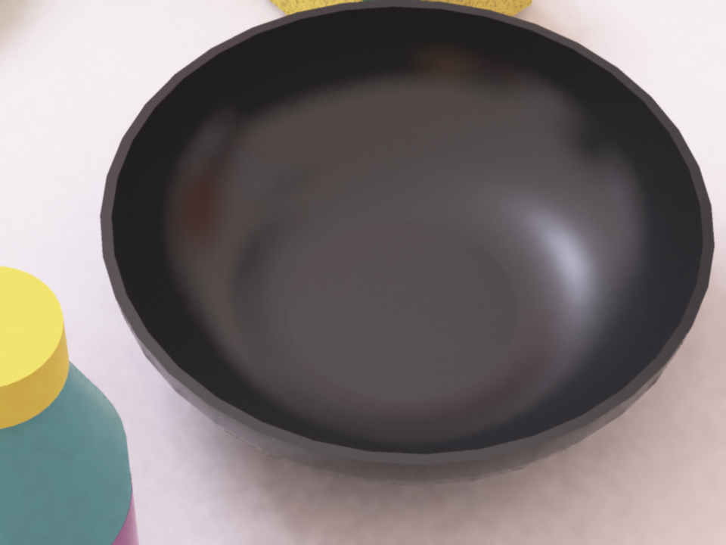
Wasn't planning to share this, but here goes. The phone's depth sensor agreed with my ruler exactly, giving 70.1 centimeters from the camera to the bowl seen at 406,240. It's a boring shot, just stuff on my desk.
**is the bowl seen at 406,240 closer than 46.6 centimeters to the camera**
Nope.

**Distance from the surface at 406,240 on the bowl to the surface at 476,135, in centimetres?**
4.5

